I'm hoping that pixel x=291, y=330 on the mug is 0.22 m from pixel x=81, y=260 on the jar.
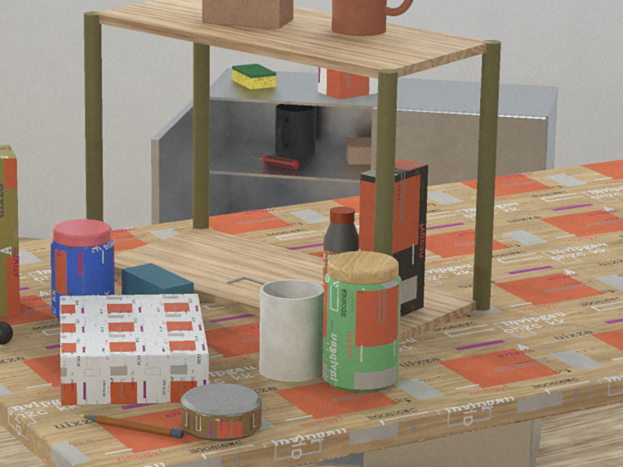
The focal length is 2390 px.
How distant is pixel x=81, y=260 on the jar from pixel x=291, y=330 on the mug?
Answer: 0.3 m
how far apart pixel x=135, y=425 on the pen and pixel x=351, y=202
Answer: 0.9 m
